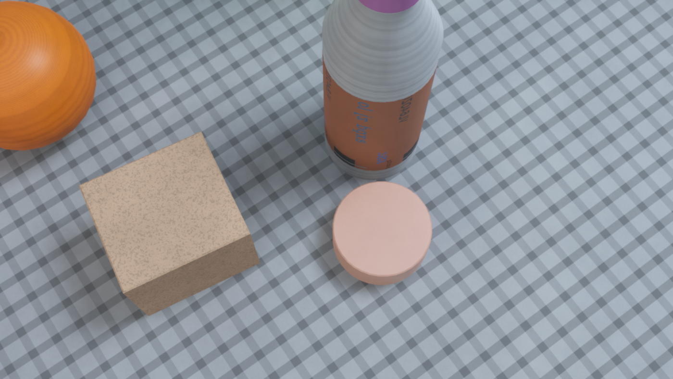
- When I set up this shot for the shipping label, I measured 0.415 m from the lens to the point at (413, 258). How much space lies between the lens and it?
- 0.415 m
